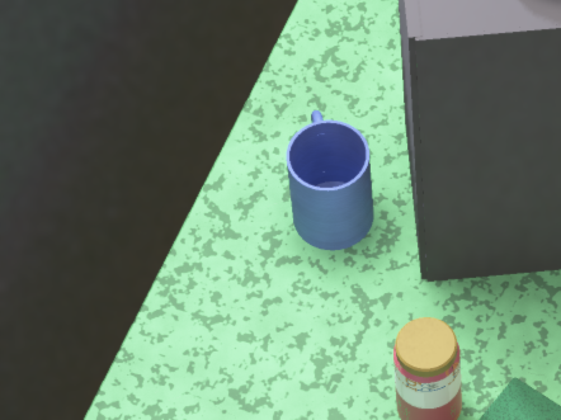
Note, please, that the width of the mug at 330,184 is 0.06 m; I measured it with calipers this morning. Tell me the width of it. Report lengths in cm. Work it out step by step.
Physical span ≈ 6.0 cm (given)
So the width is 6.0 cm.
